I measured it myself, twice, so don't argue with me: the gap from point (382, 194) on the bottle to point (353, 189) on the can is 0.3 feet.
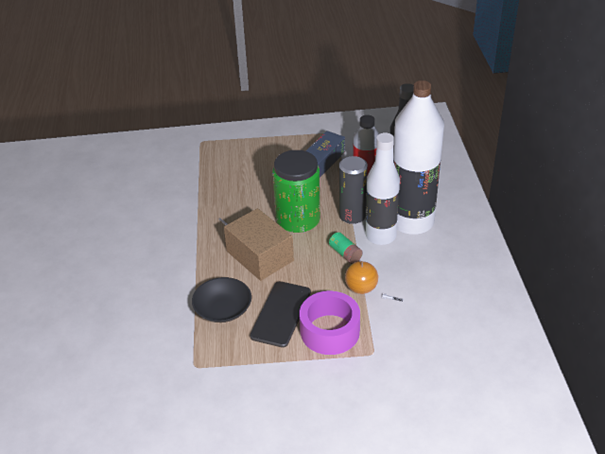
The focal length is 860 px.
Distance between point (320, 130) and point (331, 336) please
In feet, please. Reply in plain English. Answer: The distance from point (320, 130) to point (331, 336) is 2.4 feet.
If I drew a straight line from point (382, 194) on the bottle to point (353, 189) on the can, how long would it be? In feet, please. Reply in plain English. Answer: As the crow flies, point (382, 194) on the bottle to point (353, 189) on the can is 0.3 feet.
